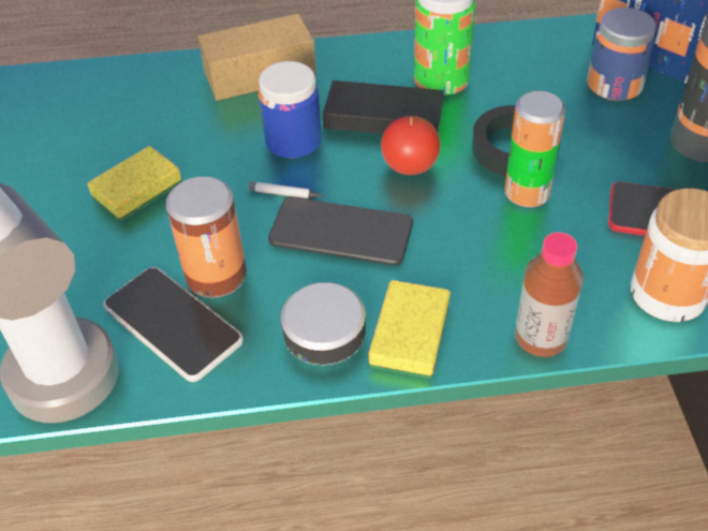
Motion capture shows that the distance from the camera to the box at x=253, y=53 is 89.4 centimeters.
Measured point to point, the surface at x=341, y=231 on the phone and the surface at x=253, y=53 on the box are 22.7 centimeters apart.
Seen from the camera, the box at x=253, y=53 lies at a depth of 89.4 centimeters.
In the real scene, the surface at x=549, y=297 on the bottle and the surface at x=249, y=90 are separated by 42.1 centimeters, point to point.
